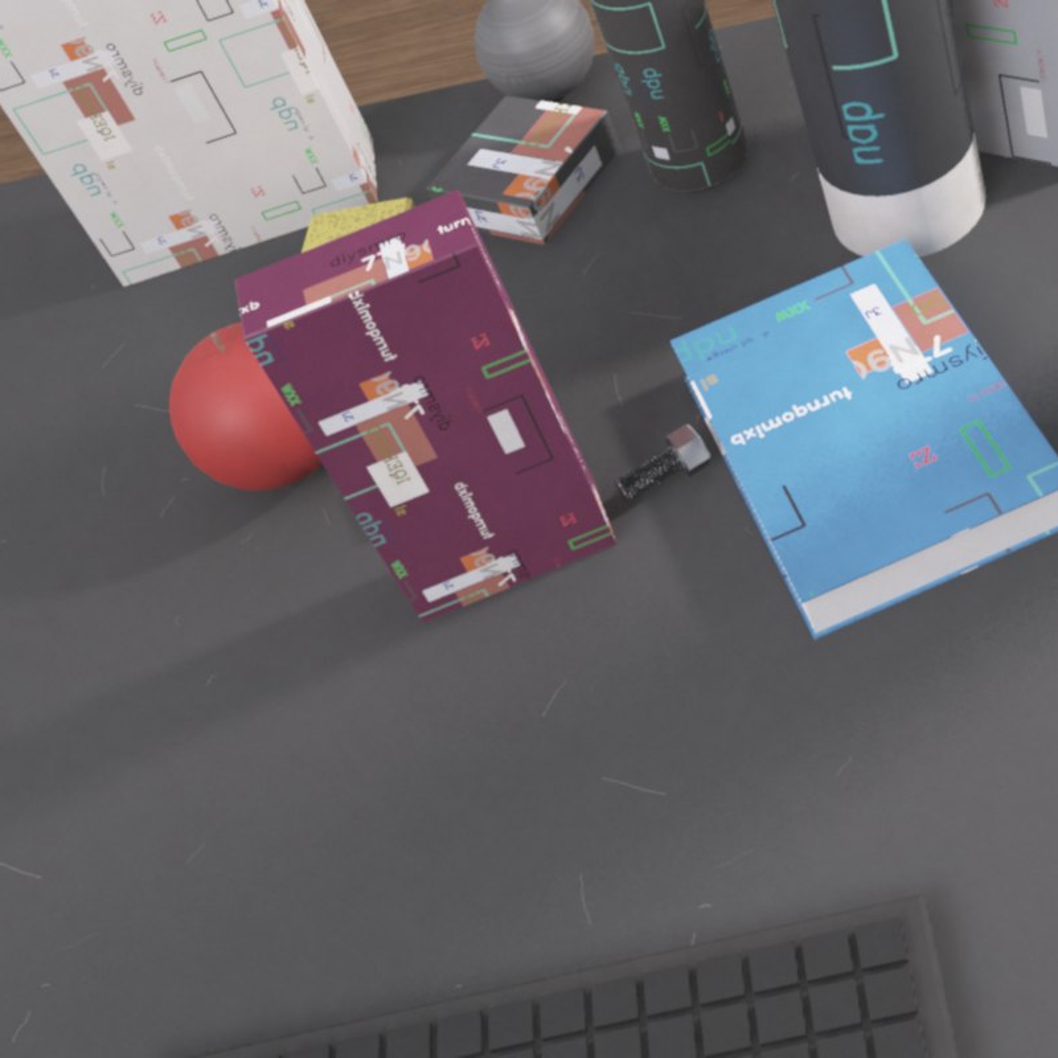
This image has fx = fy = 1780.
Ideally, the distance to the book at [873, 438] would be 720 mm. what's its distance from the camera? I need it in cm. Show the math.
Real size ≈ 12.0 cm
Endpoints: (744, 497), (997, 370)
Size in the image = √((997 - 744)² + (497 - 370)²) = 283 px
Distance = focal length × real size / size in the image = 1780 × 12.0 / 283 = 75.5 cm
